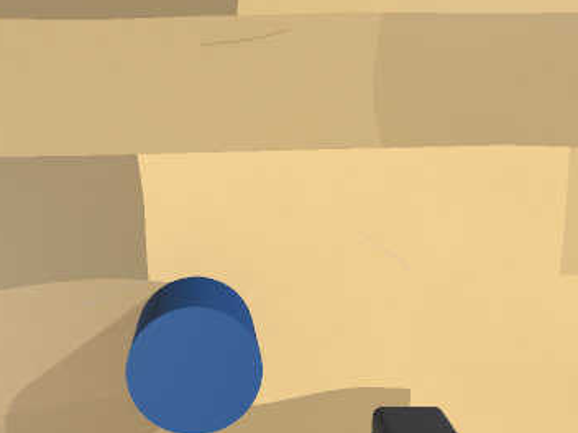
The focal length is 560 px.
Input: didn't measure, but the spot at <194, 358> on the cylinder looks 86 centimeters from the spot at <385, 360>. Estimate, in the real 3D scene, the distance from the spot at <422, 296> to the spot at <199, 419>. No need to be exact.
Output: 7 centimeters
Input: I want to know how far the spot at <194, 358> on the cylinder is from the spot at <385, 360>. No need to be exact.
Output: 6 centimeters
